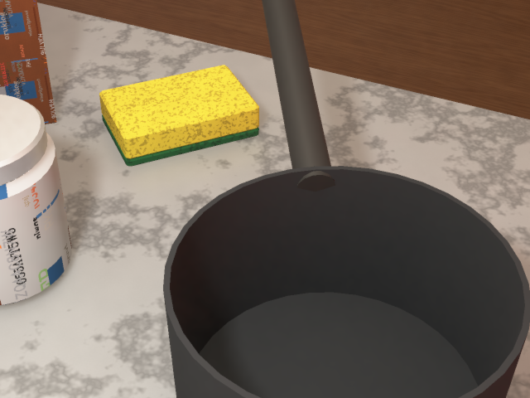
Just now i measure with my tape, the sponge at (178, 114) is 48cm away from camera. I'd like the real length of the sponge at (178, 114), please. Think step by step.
Depth = 48.0 cm, as given
Endpoints: (107, 130), (251, 97)
Apparent size = sqrt((251 - 107)^2 + (130 - 97)^2) = 148 px
Focal length: about 870 px
Physical size = depth * apparent size / focal length = 48.0 * 148 / 870 = 8.2 cm
